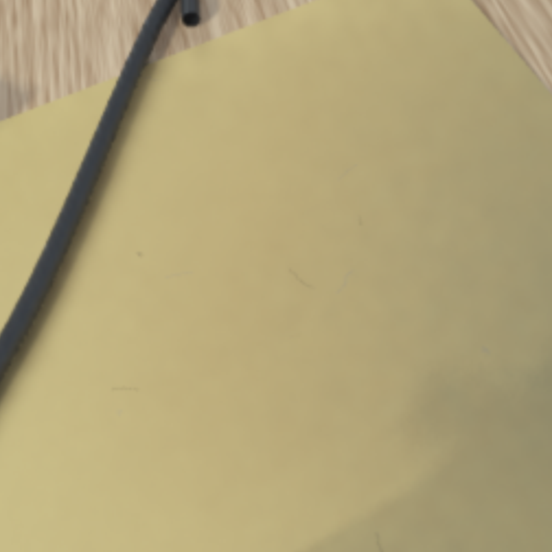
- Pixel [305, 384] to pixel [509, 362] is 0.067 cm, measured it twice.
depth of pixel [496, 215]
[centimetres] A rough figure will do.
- About 19 cm.
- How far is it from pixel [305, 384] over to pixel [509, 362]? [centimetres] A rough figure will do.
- Roughly 4 cm. The 0.067 cm figure must have the wrong number or unit.
